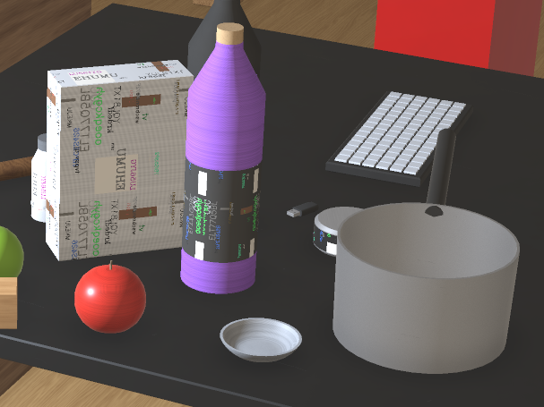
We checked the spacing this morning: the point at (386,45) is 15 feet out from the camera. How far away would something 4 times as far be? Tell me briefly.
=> That comes to 60 feet.
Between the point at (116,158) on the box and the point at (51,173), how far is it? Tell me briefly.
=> It comes to 0.4 feet.
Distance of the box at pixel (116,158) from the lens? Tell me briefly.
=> The depth is 10.3 feet.
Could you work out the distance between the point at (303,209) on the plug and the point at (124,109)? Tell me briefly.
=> 1.4 feet
